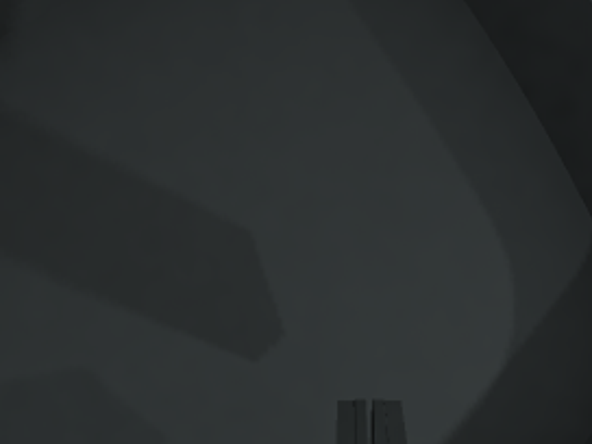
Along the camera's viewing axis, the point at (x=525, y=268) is 6.4 inches out.
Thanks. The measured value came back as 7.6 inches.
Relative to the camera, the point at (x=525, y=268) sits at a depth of 7.6 inches.
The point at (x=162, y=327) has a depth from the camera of 5.4 inches.
